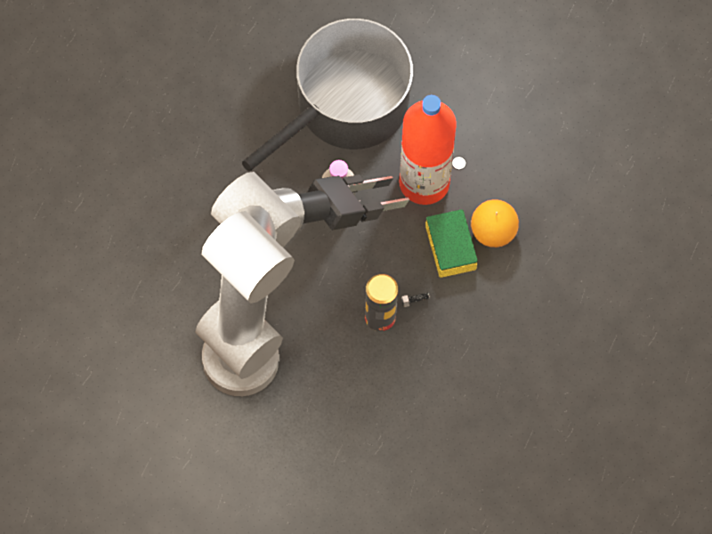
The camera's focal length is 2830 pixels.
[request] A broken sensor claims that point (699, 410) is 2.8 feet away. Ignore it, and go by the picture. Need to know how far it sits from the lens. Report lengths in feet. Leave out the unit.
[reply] 15.6
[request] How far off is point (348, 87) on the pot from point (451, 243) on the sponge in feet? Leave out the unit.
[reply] 1.2
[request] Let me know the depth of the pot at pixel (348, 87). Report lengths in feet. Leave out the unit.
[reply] 16.3
